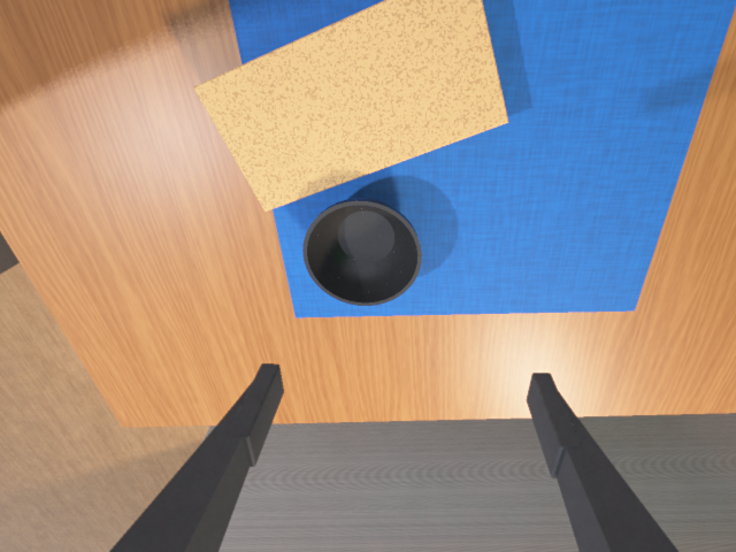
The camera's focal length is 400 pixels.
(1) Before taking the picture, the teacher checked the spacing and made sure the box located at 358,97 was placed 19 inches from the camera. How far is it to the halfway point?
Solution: 9.5 inches
